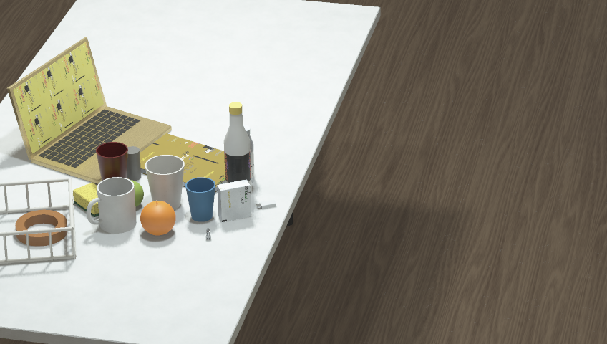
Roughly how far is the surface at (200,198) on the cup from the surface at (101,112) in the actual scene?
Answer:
Roughly 1.9 feet.
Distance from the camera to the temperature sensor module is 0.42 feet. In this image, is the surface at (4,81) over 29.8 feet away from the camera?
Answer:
no
